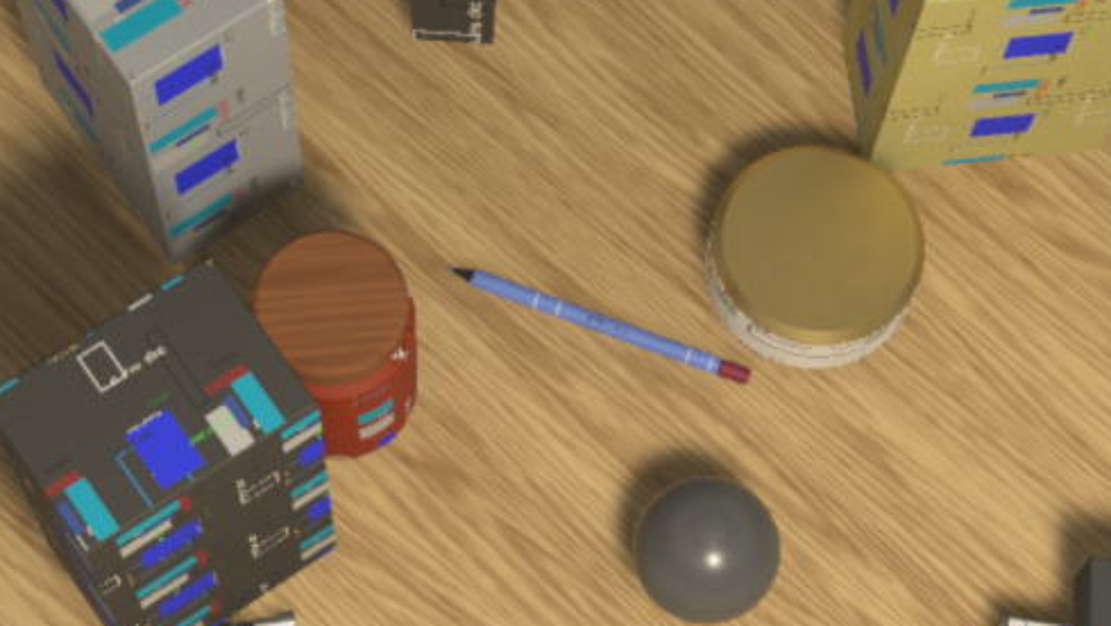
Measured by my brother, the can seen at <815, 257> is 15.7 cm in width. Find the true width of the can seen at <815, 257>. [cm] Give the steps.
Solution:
Real size ≈ 15.7 cm (your figure)
No estimate is needed, so the answer is 15.7 cm.
